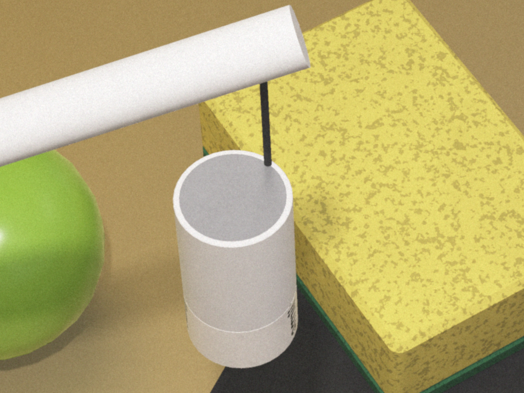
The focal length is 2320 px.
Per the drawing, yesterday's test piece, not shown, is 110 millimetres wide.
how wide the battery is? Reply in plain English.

I'd estimate 25 millimetres.

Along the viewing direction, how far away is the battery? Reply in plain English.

Roughly 499 millimetres from the viewpoint.

